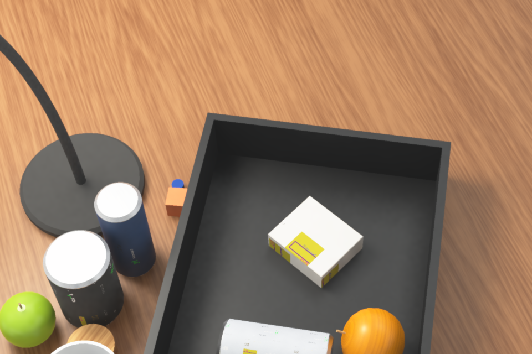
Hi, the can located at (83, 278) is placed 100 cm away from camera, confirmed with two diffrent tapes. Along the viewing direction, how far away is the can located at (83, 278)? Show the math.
Distance from the camera = 100.0 cm (given)
Answer: 100.0 cm
